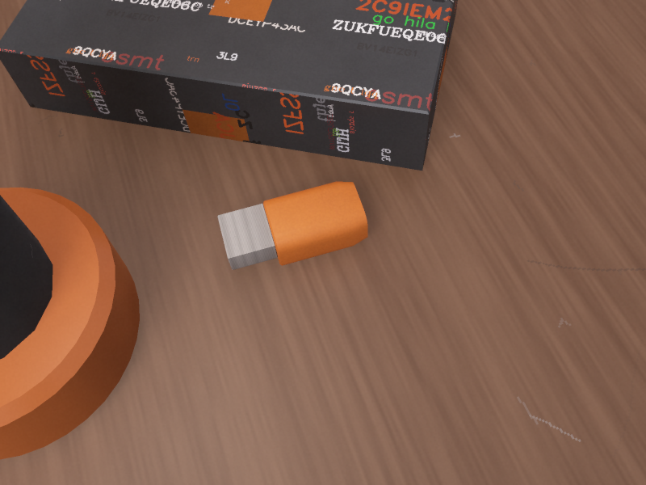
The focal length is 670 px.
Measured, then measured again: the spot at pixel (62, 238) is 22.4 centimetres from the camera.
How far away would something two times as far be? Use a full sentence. It works out to 44.8 centimetres.
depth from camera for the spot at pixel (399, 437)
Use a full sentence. The scene depth at the spot at pixel (399, 437) is 21.9 centimetres.
